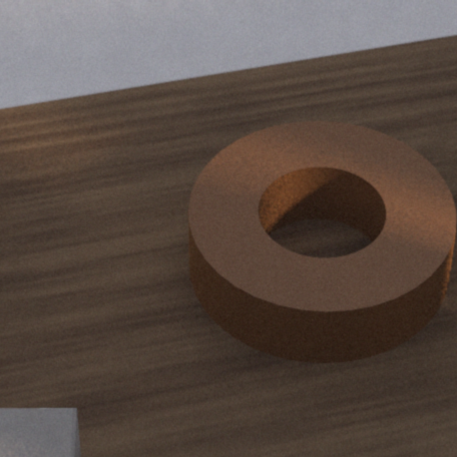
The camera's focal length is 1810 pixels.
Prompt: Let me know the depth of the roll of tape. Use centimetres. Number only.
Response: 43.3

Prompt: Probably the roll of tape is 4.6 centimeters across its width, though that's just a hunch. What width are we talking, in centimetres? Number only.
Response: 6.5

